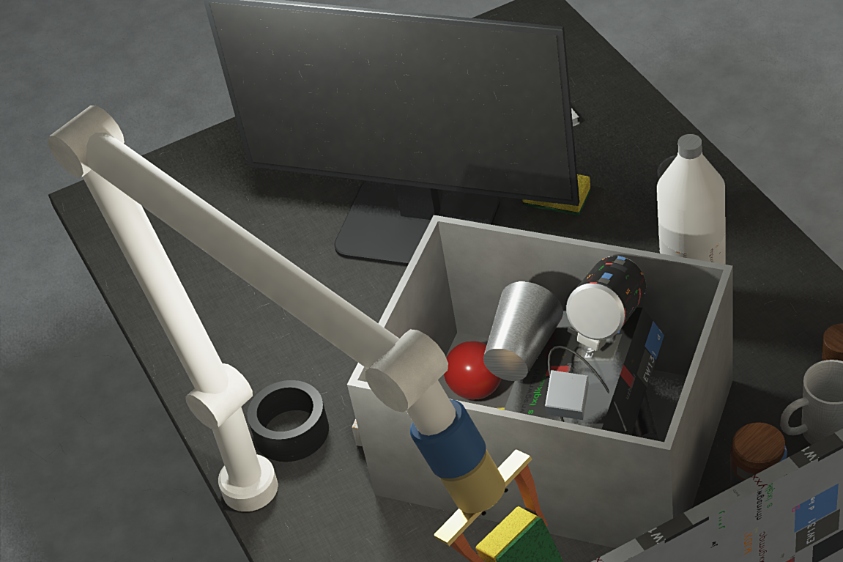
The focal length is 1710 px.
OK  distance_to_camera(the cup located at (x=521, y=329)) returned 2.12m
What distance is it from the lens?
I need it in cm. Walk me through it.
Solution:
Depth ≈ 212.0 cm, as given
Answer: 212.0 cm
